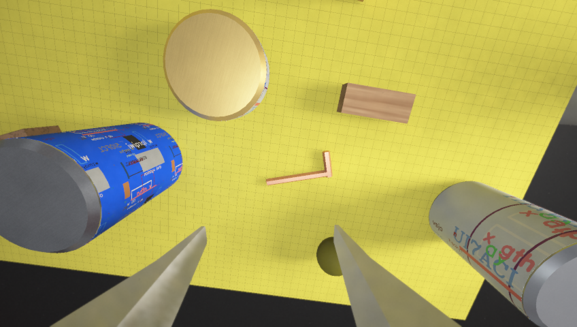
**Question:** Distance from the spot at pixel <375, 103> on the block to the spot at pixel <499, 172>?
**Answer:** 16.5 centimeters

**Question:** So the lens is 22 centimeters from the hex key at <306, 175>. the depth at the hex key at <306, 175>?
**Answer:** 22 centimeters

